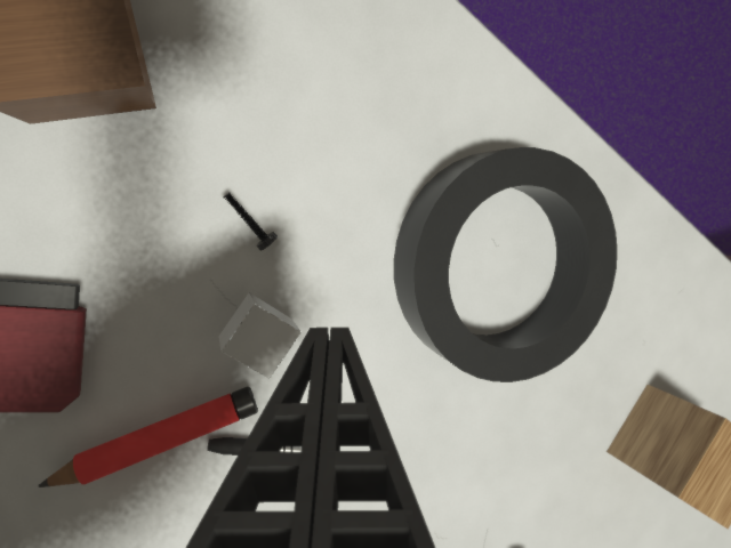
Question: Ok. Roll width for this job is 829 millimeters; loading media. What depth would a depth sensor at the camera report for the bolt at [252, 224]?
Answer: 204 millimeters.

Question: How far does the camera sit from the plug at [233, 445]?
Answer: 216 millimeters.

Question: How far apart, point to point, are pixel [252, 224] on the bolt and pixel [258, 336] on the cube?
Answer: 46 millimeters.

